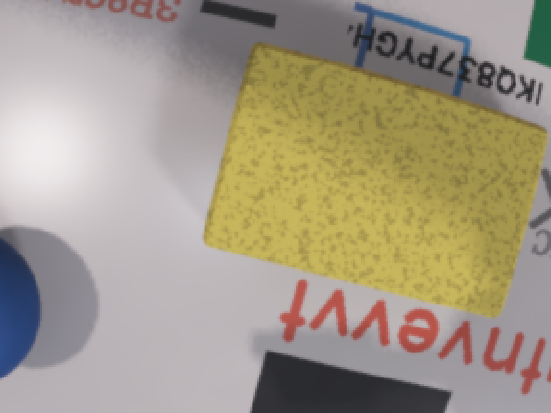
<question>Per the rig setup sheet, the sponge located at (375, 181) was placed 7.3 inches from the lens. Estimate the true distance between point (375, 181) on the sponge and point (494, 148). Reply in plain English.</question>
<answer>It comes to 1.6 inches.</answer>
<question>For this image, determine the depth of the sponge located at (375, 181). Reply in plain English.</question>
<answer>You said it's 7.3 inches.</answer>
